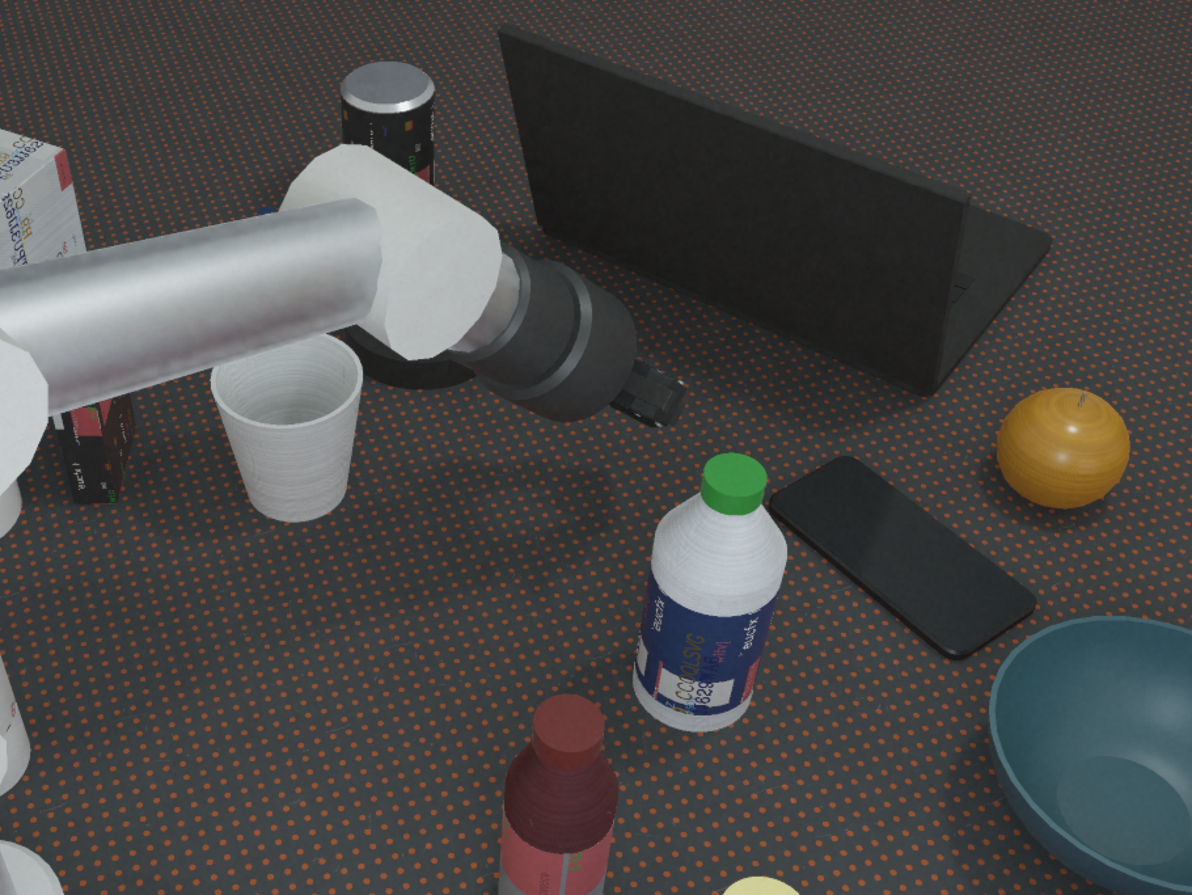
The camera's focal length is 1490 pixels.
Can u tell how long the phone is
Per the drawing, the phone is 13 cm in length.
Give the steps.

Real span ≈ 13.0 cm, as given
No estimate is needed, so the answer is 13.0 cm.
